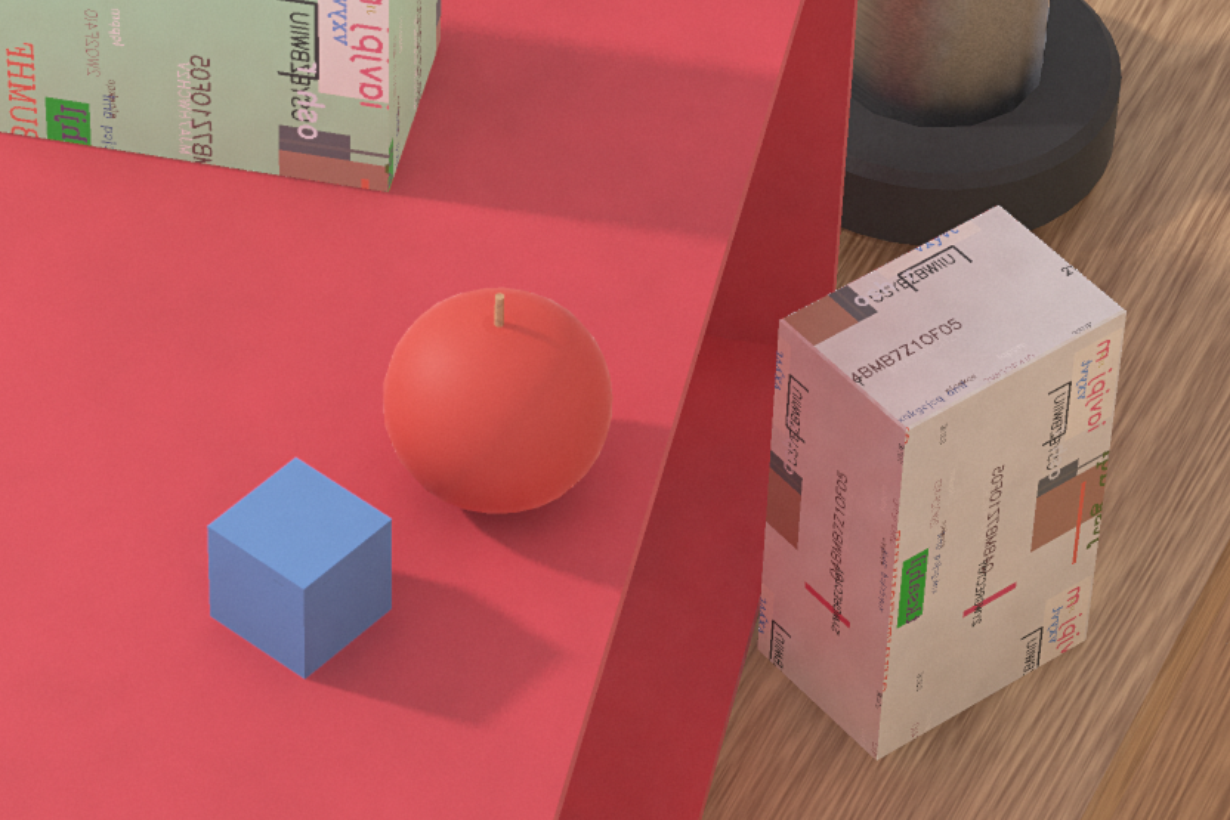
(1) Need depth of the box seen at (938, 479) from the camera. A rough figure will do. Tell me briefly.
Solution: Looks like 1.8 m.
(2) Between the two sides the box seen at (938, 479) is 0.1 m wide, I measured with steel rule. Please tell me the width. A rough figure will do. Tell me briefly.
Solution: 0.1 m wide.
